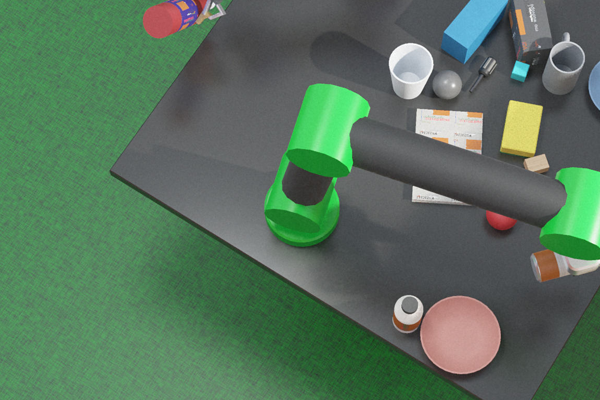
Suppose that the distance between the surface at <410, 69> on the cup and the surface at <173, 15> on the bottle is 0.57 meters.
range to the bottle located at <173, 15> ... 3.28 meters
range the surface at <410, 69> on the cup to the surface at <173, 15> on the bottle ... 0.57 meters
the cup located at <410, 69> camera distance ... 3.53 meters
